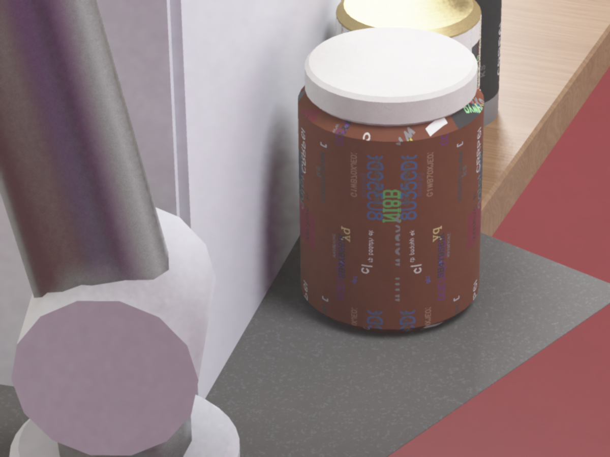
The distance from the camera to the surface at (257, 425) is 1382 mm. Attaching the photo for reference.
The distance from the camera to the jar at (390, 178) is 1408 mm.
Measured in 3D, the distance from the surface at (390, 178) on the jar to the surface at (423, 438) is 1953 mm.
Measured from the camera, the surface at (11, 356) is 1412 mm away.
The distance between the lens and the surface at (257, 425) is 1382 mm.
